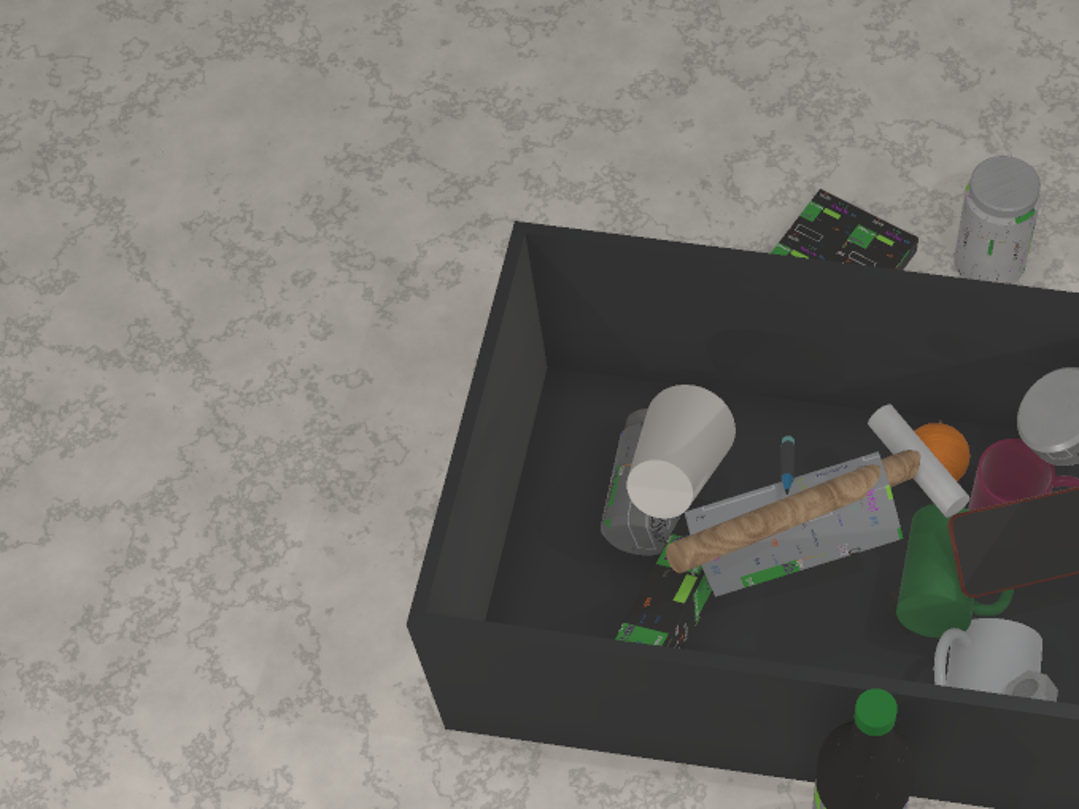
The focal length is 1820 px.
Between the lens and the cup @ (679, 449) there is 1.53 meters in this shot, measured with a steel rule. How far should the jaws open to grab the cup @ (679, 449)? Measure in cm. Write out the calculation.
Distance from the camera = 153.0 cm (as stated)
Edge pixels: (640, 441), (717, 464)
Apparent span = √((717 - 640)² + (464 - 441)²) = 80 px
Physical span = distance from the camera · apparent span / focal length = 153.0 · 80 / 1820 = 6.7 cm
